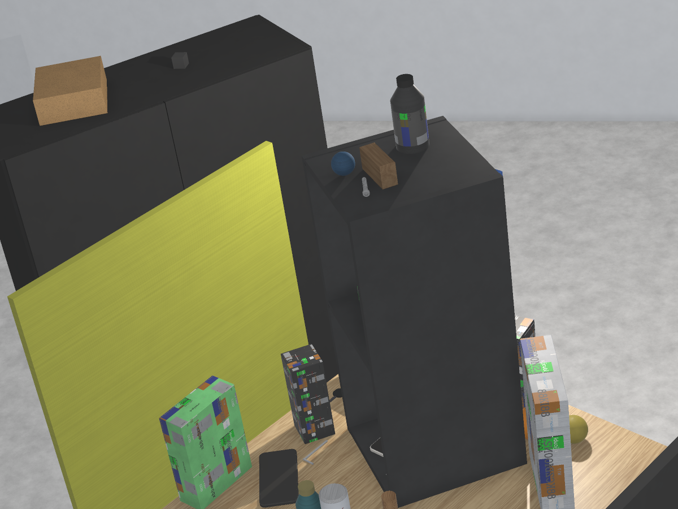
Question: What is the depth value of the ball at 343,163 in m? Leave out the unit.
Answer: 2.51

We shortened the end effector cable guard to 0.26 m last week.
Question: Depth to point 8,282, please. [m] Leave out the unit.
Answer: 5.33

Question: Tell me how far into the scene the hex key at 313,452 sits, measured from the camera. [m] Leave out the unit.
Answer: 2.91

